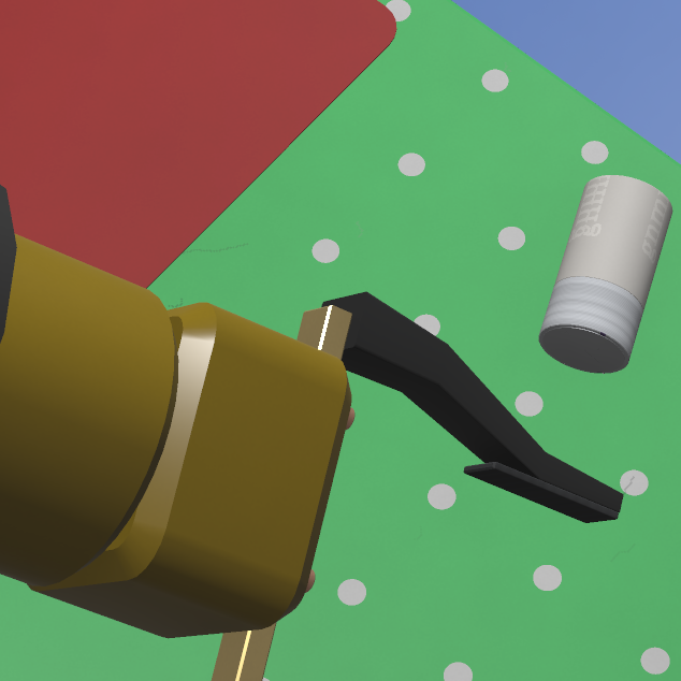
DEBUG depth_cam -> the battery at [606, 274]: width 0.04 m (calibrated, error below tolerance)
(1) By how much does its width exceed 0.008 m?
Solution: That comes to 0.032 m.
